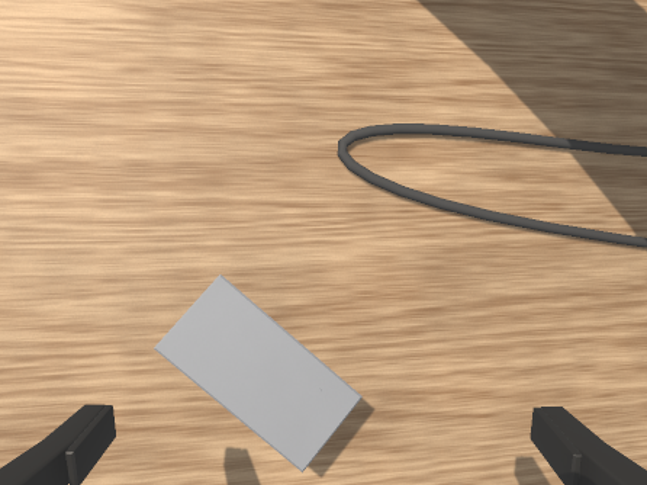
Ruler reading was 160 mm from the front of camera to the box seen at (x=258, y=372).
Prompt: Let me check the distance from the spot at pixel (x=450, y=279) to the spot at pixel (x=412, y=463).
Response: 77 mm

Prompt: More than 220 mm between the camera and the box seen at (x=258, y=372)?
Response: no

